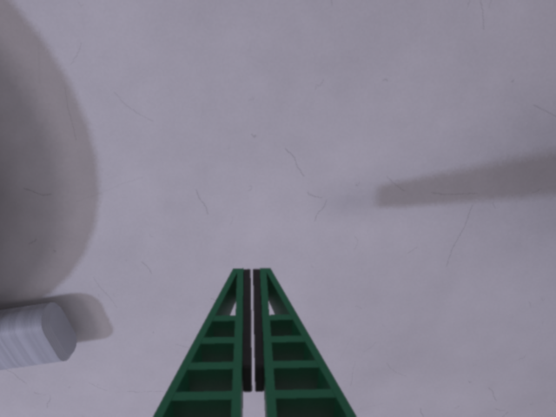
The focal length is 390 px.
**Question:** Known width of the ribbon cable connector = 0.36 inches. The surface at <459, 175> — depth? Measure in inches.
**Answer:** 6 inches

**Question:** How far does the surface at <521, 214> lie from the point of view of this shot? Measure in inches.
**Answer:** 6 inches

